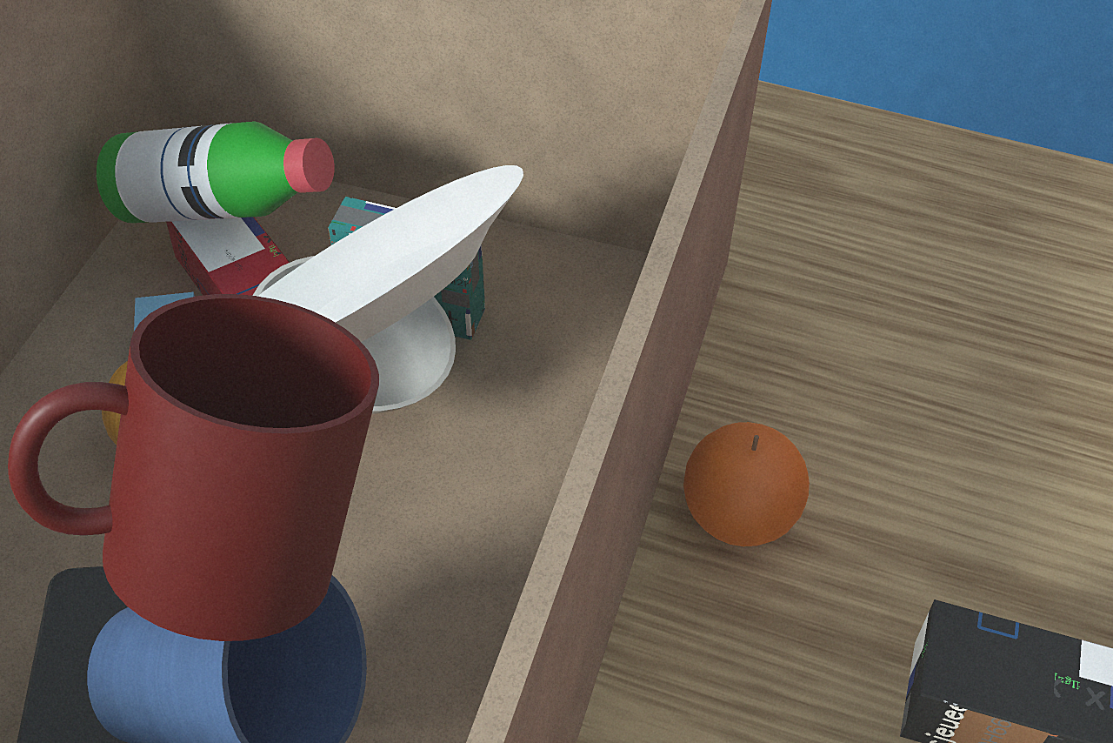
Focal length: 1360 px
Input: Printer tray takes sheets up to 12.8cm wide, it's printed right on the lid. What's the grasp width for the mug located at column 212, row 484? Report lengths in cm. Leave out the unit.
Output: 11.6
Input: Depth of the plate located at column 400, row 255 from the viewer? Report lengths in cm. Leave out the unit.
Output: 72.2
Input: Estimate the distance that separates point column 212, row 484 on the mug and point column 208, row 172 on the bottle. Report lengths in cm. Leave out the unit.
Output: 35
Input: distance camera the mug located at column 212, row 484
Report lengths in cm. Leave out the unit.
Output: 46.1
